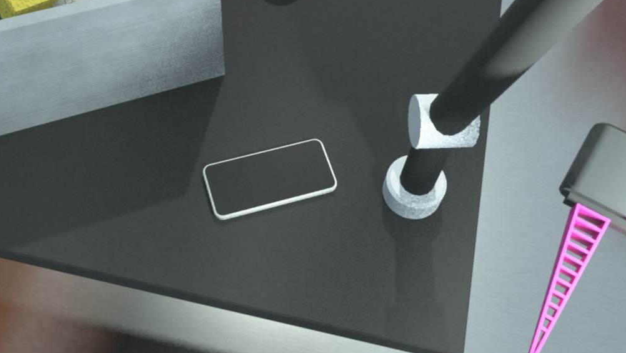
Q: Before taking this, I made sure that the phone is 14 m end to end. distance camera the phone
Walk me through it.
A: 14 m can't be right, so I'll go by the picture.
True size ≈ 14.4 cm
Edges: (209, 194), (329, 162)
Apparent size = √((329 − 209)² + (194 − 162)²) = 124 px
Focal length ≈ 720 px
Depth = focal length × true size ÷ apparent size = 720 × 14.4 ÷ 124 = 83.6 cm
